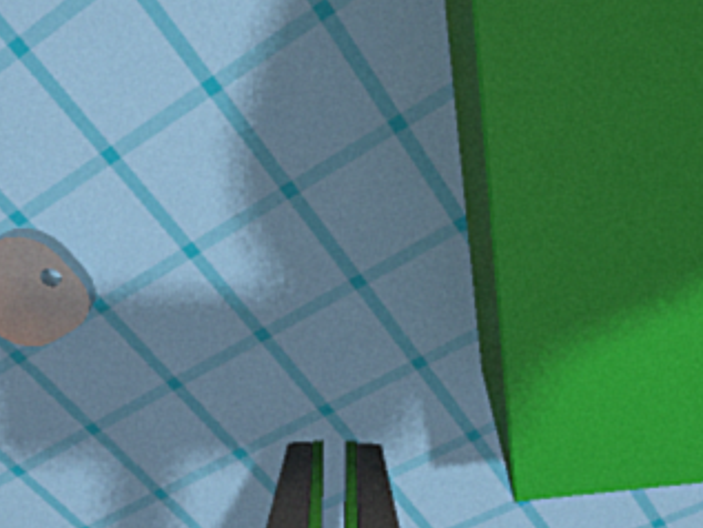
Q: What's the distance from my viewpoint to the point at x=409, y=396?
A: I'd say 6 in.
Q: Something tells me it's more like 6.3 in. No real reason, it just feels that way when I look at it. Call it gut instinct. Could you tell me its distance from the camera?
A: Maybe 6 in.
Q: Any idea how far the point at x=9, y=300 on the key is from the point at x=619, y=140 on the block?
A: The distance is about 4.4 in.
